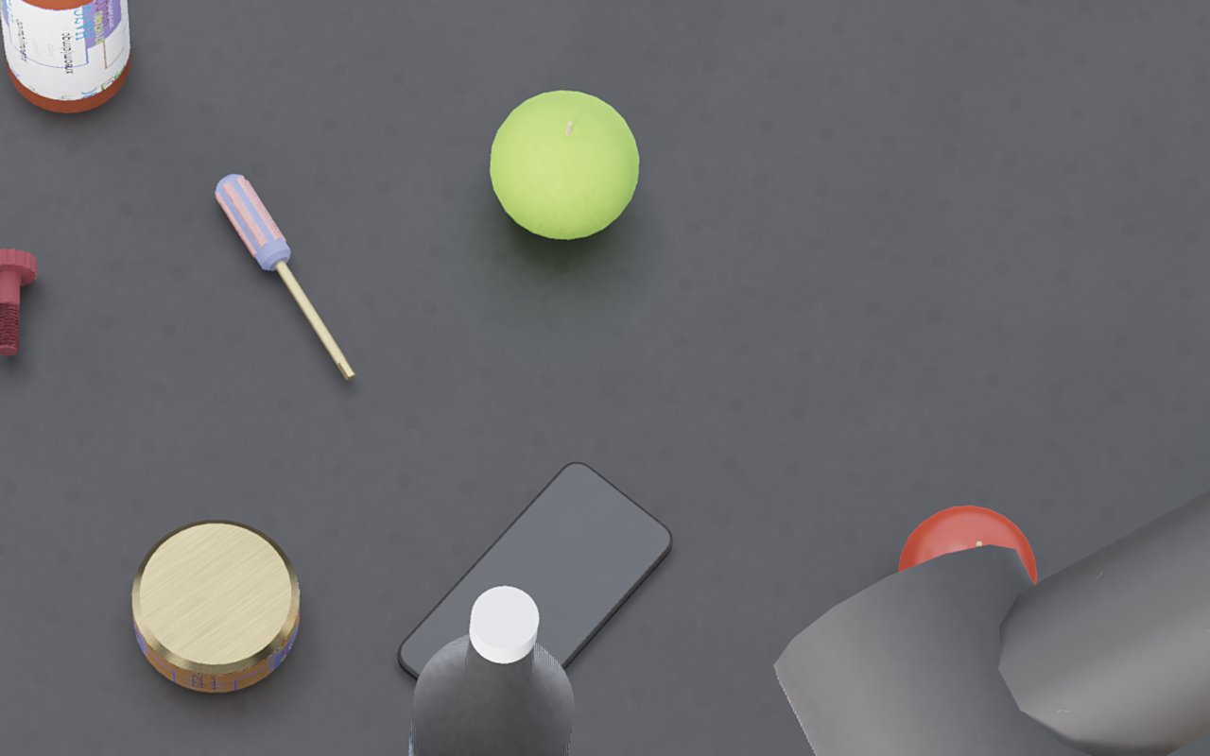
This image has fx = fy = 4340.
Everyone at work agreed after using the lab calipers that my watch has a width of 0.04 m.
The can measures 0.08 m across.
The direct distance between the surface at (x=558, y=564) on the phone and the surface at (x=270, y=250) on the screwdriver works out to 0.23 m.
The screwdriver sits 2.31 m from the camera.
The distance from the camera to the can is 2.21 m.
